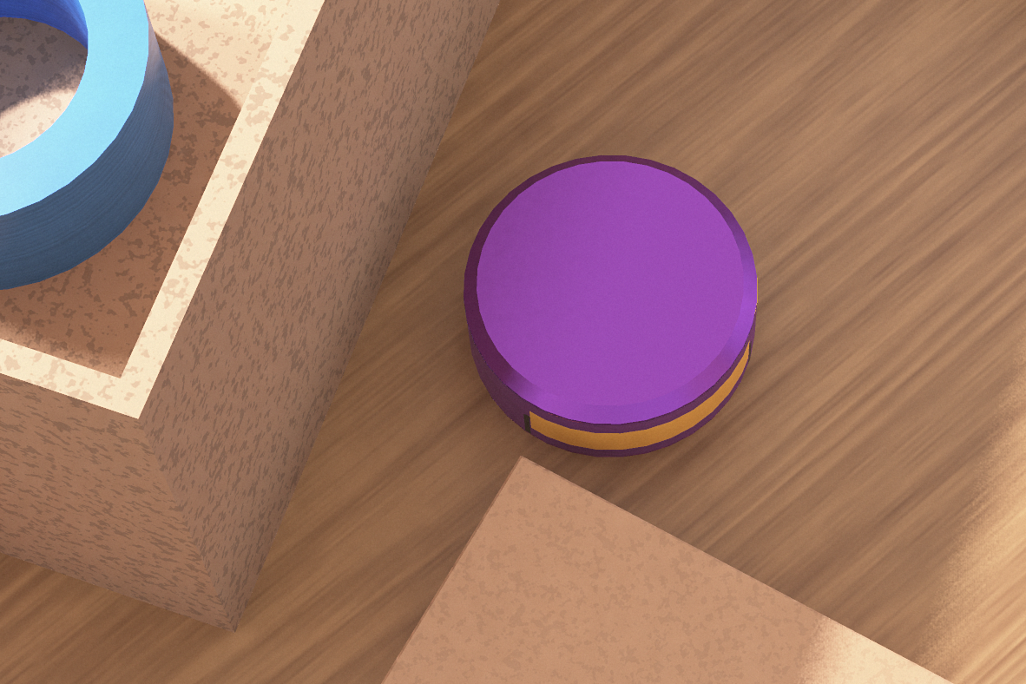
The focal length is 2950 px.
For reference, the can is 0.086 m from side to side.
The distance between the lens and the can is 0.866 m.
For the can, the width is 0.086 m.
